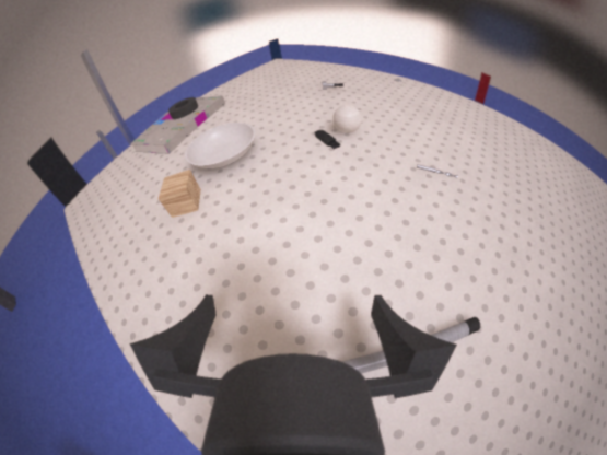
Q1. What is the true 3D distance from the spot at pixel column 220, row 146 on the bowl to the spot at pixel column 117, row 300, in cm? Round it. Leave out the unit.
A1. 27

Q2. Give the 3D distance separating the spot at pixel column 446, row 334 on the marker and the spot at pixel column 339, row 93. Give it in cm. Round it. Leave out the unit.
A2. 46

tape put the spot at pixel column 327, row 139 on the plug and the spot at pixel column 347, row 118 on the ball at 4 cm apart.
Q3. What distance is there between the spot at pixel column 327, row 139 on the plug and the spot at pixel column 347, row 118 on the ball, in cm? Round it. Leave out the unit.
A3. 4

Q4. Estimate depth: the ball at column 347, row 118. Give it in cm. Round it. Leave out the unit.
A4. 31

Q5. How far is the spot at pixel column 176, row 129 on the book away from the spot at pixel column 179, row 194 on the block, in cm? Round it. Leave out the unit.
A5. 21

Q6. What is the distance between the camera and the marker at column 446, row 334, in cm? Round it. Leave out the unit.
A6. 16

